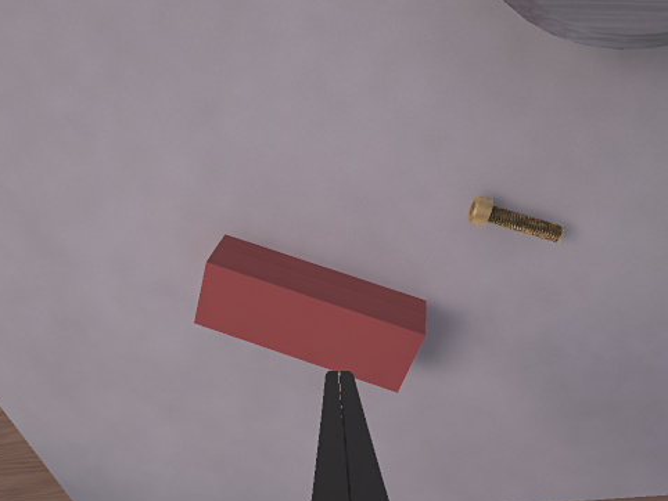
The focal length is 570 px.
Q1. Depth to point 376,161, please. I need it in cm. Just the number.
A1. 19.2

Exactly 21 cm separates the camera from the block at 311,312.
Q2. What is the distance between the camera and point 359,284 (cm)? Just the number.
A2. 22.3

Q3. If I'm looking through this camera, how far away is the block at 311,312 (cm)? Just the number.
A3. 21

